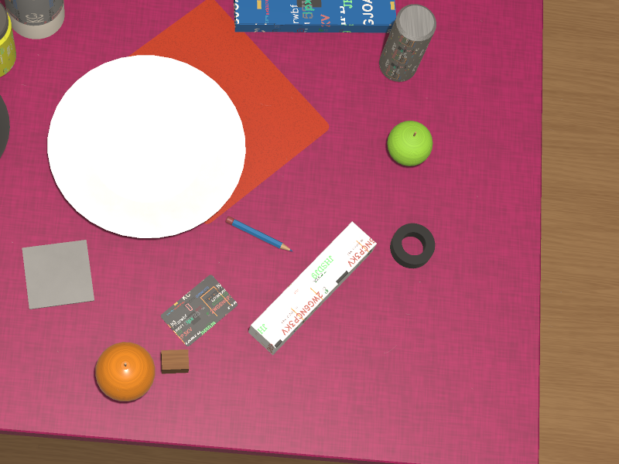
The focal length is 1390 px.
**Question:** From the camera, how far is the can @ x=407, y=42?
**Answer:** 5.9 ft

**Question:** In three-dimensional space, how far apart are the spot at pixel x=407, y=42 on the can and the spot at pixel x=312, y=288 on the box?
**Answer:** 1.1 ft

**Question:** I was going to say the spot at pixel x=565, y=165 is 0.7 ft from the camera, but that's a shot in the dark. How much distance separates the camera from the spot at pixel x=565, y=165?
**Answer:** 8.9 ft

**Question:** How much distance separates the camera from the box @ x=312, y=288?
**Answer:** 5.8 ft

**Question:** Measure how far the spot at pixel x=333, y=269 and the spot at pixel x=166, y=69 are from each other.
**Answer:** 1.2 ft

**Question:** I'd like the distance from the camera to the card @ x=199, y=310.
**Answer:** 5.8 ft

